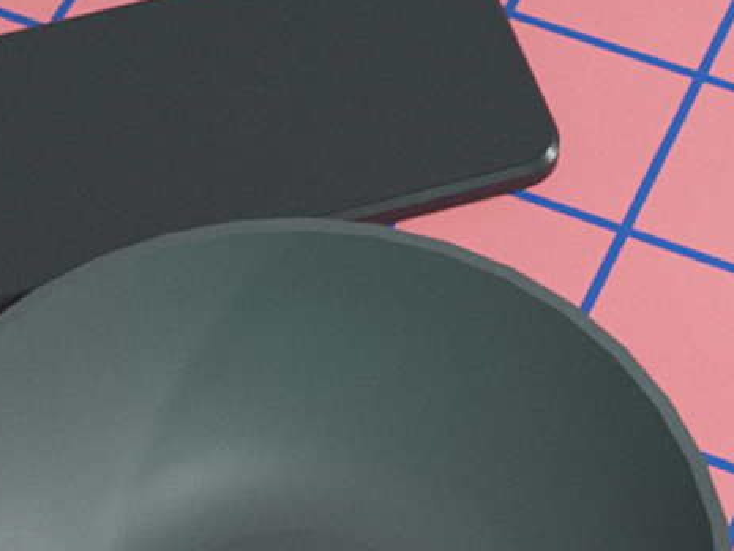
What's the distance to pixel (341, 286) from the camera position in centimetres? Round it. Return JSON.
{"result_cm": 55}
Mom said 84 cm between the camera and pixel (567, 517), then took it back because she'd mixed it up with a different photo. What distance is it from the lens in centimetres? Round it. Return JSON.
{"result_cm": 53}
